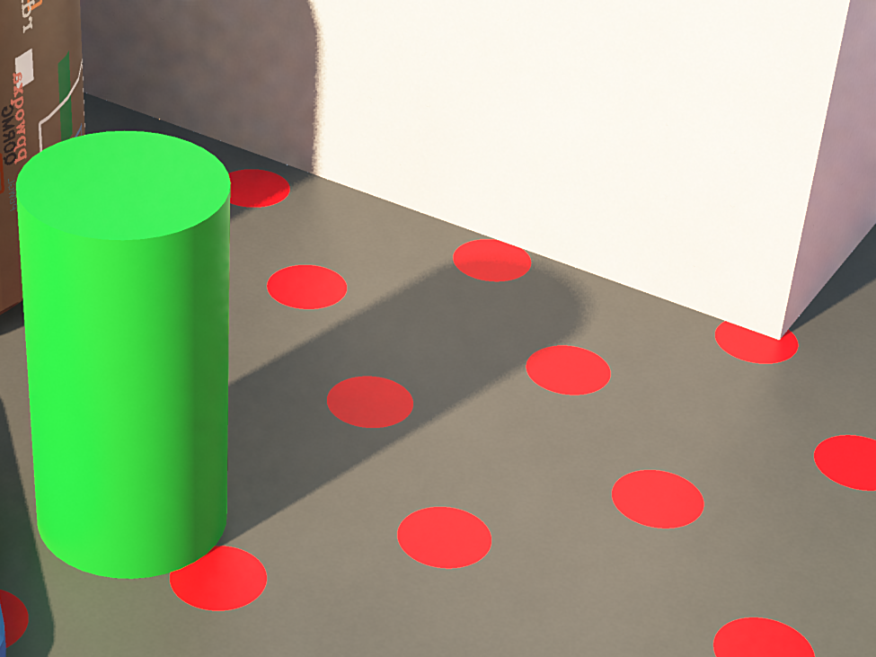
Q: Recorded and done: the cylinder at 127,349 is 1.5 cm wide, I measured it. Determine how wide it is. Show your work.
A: Physical size = 1.5 cm (your figure)
So the width is 1.5 cm.
